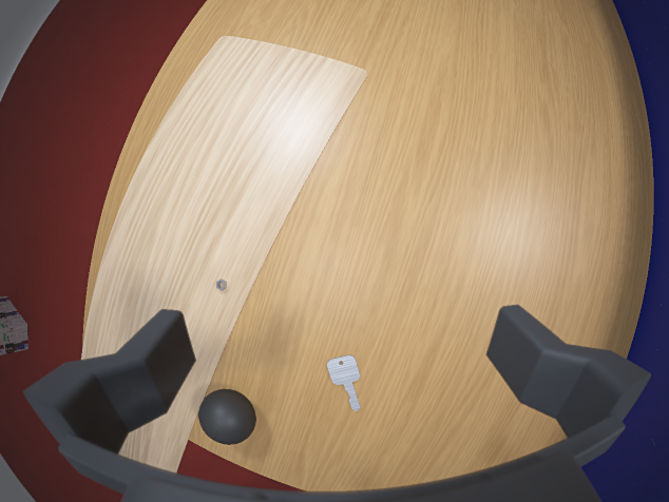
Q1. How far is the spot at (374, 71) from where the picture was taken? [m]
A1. Approx. 0.258 m.

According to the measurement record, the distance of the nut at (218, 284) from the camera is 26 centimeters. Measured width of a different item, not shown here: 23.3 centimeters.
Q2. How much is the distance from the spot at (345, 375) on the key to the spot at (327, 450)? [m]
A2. Approx. 0.094 m.

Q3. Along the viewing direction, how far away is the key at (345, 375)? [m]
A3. Approx. 0.245 m.

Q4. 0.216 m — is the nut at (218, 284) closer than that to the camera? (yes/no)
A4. No.

